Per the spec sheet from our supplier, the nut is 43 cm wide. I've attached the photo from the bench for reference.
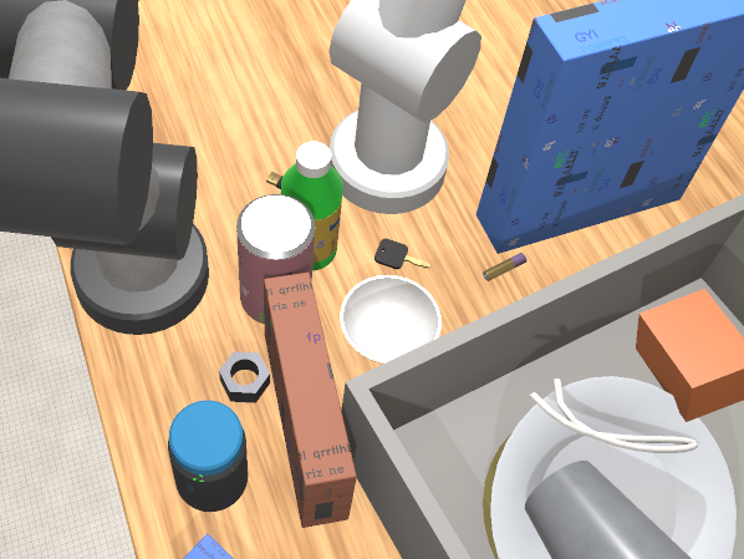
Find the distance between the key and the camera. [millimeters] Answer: approximately 948 millimeters
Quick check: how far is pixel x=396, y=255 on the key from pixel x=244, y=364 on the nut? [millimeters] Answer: approximately 186 millimeters
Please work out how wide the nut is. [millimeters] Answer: About 43 millimeters, going by the photo. Is 43 cm a typo?
